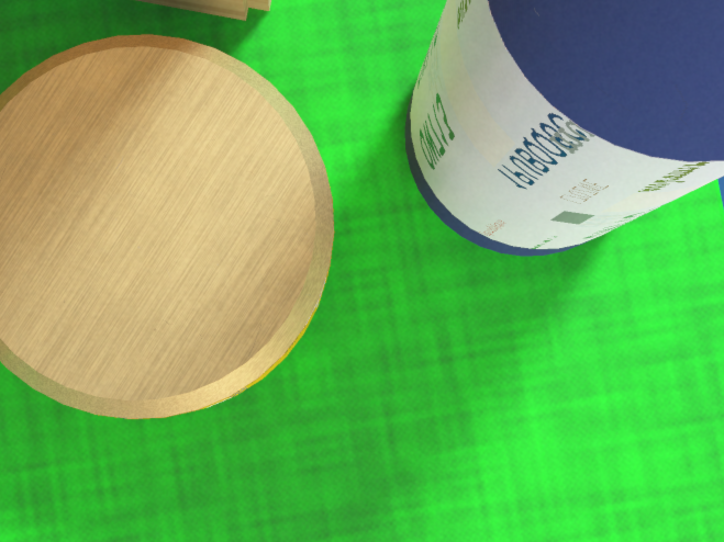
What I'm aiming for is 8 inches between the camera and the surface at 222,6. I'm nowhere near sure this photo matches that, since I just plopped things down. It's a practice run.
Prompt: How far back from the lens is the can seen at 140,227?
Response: 9 inches.

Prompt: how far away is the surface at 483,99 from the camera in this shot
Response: 7 inches.

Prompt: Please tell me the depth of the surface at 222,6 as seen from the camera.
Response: 10.3 inches.

